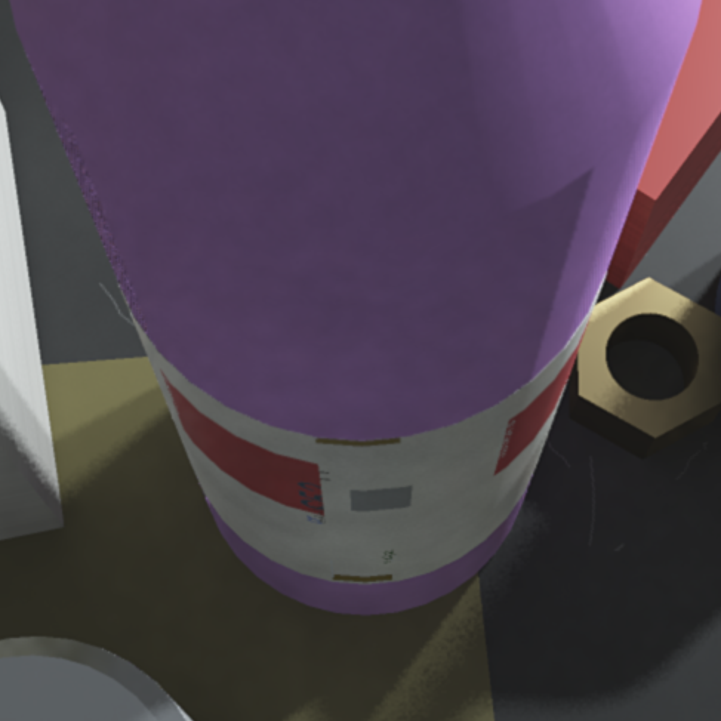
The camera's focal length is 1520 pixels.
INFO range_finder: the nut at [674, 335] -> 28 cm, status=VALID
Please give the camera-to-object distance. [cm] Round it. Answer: 28
